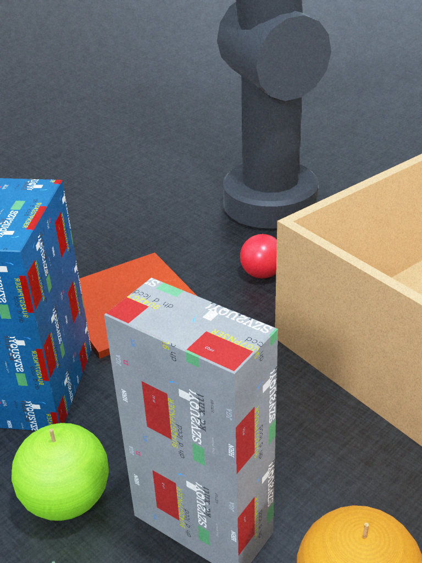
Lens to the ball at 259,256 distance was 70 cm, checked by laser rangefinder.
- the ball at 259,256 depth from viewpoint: 70 cm.
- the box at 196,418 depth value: 40.3 cm.
